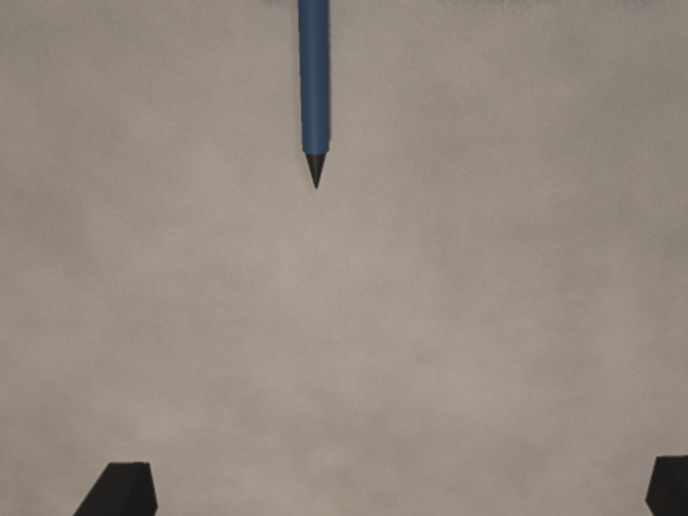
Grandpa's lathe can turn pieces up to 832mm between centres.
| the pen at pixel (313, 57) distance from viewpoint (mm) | 185 |
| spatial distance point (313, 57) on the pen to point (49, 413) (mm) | 188 |
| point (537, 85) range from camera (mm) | 196 |
